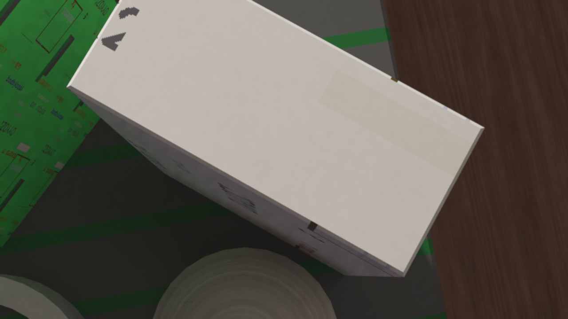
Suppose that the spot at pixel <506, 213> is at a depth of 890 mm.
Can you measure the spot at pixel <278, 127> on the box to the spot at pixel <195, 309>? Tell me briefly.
91 mm

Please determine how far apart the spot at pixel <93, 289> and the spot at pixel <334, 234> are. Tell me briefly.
It comes to 148 mm.

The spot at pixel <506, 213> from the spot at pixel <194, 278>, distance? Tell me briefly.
706 mm

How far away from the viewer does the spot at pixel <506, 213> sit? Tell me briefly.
890 mm from the camera.

